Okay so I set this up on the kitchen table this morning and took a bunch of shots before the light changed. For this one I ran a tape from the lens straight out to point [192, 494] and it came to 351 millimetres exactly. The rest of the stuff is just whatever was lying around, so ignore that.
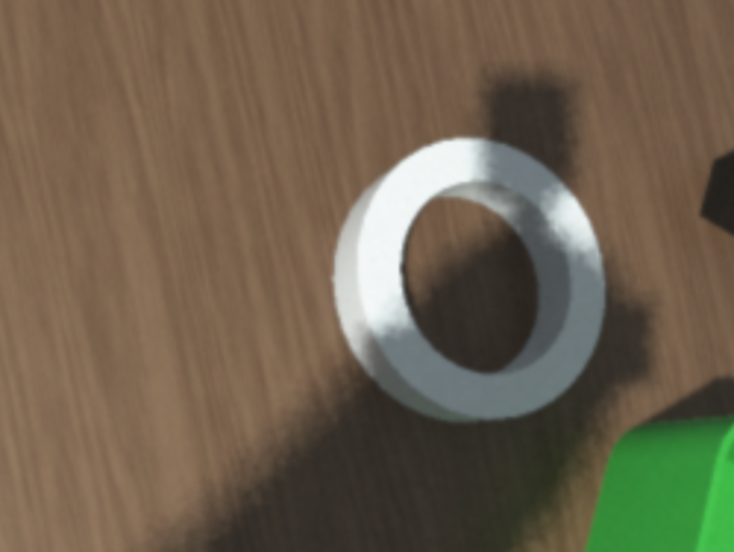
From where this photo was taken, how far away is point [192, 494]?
351 millimetres
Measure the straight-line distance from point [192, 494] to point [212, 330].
59 millimetres
